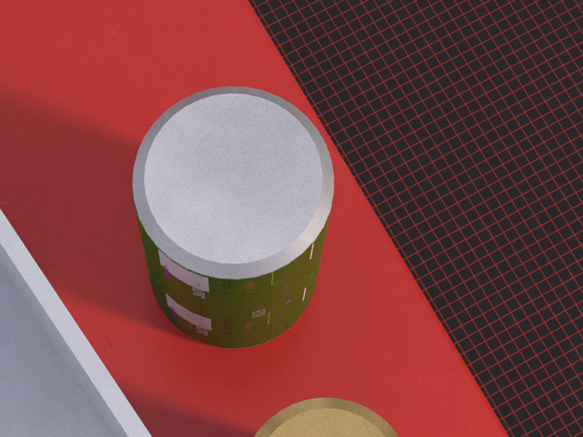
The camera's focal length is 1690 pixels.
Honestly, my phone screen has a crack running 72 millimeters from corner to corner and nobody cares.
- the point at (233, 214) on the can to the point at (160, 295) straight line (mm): 92
